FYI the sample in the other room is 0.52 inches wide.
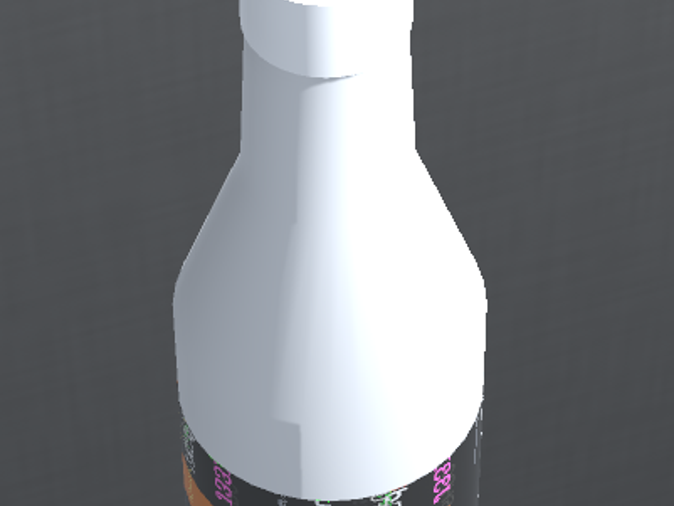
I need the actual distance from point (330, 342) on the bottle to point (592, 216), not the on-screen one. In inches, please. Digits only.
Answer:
8.1
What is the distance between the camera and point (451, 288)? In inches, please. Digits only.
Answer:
24
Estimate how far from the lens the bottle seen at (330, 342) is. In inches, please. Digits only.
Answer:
23.6
